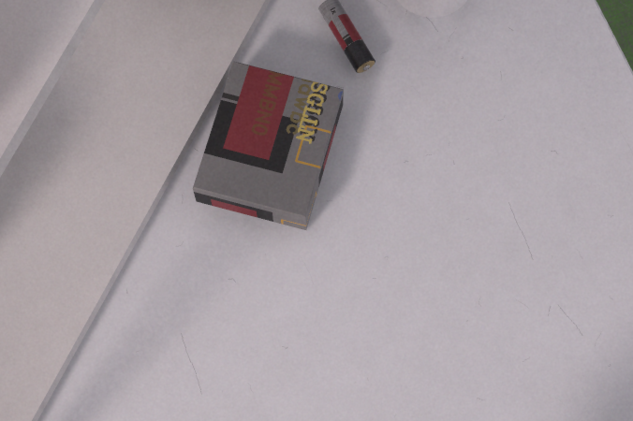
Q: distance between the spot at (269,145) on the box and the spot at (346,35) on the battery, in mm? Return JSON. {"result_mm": 93}
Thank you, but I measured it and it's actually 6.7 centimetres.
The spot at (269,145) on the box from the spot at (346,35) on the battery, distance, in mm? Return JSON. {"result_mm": 67}
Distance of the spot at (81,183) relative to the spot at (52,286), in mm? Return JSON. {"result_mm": 48}
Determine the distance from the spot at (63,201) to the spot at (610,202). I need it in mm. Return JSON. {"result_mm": 241}
